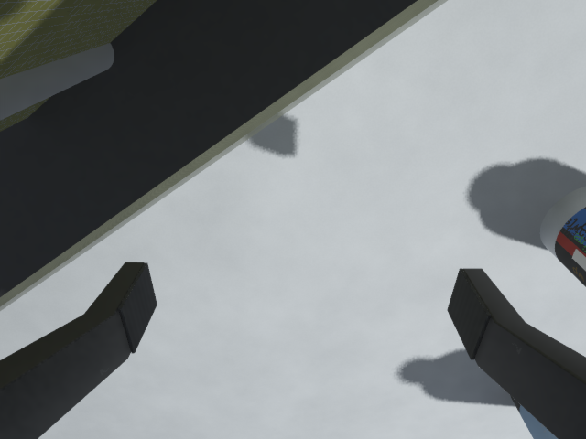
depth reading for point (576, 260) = 20 centimeters.
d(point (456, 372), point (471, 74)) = 23.4 centimeters.
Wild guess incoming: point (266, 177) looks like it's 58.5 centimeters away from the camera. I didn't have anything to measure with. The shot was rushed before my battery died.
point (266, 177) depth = 20.7 centimeters.
